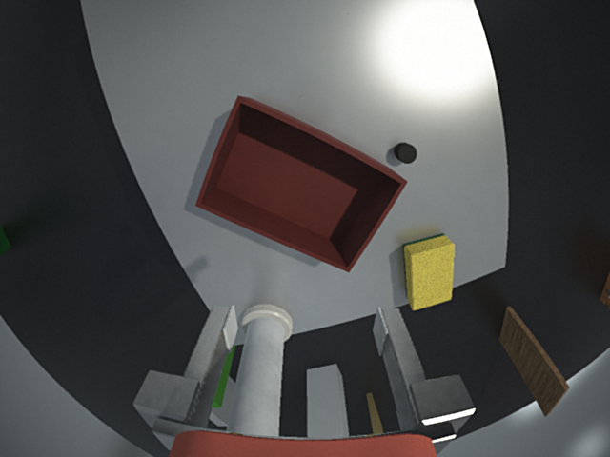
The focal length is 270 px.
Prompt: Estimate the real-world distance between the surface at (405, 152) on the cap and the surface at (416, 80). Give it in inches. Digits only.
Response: 4

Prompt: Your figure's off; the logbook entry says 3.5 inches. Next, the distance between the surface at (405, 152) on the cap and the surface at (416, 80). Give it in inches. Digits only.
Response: 3.5

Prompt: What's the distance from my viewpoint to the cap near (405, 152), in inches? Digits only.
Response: 11.2

